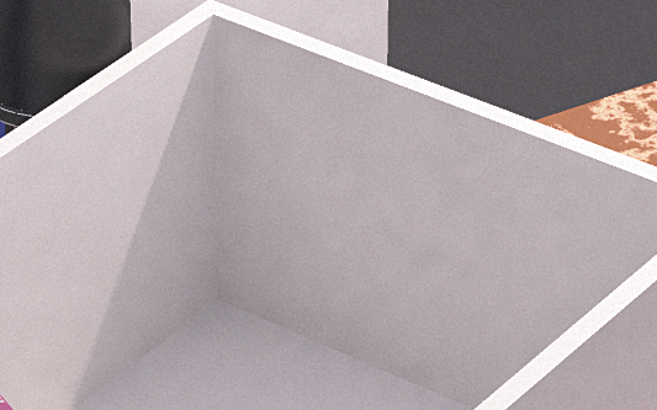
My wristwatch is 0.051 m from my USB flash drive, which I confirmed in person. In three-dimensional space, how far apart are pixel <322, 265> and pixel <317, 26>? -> about 0.6 m
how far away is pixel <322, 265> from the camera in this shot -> about 1.8 m
